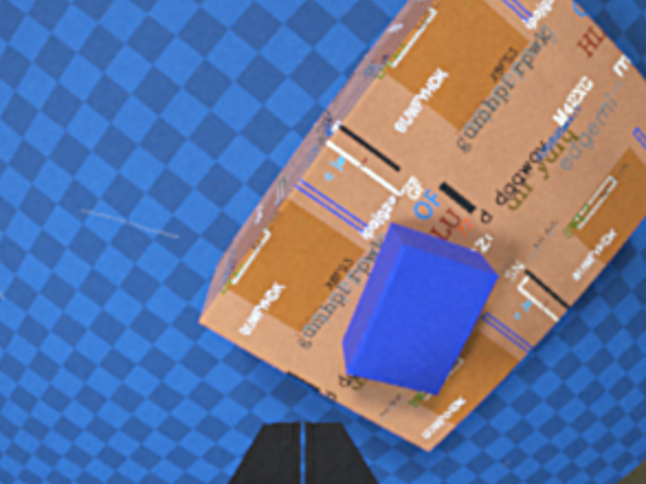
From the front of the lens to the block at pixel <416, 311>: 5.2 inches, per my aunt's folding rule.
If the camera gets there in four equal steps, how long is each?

It works out to 1.3 inches.

